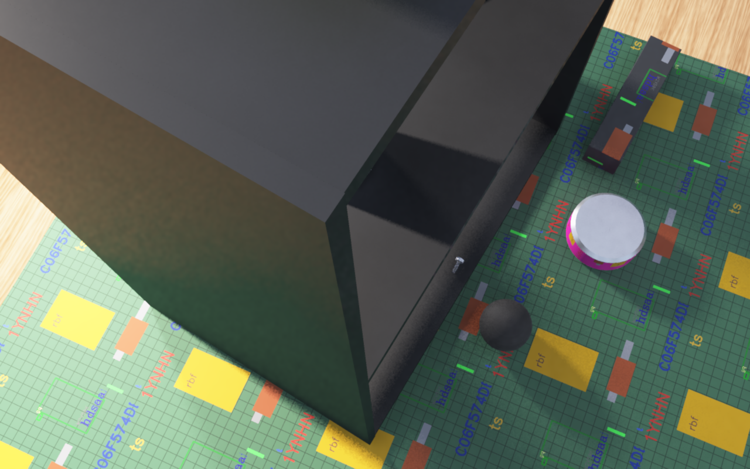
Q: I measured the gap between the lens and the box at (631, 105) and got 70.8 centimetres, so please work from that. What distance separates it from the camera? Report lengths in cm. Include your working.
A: Distance = 70.8 cm (your figure)
There's nothing to calculate: the depth is 70.8 cm.
